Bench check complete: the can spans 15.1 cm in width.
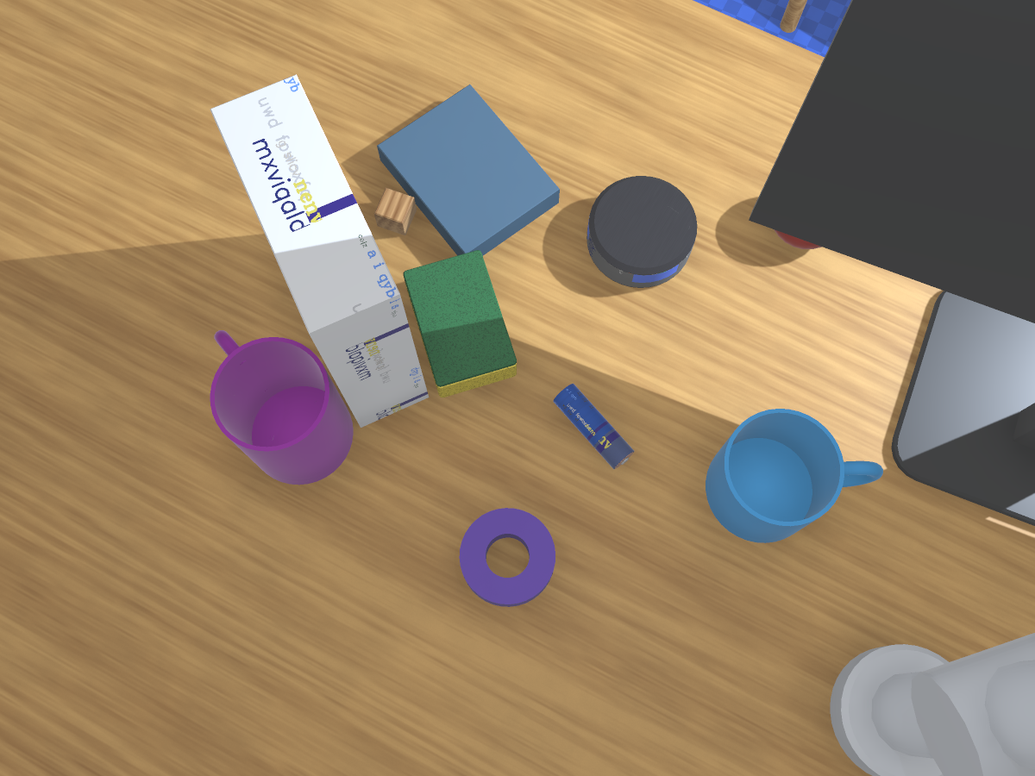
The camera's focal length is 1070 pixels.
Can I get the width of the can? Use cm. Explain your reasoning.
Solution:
Real size: about 15.1 cm (from the question)
No estimate is needed, so the answer is 15.1 cm.
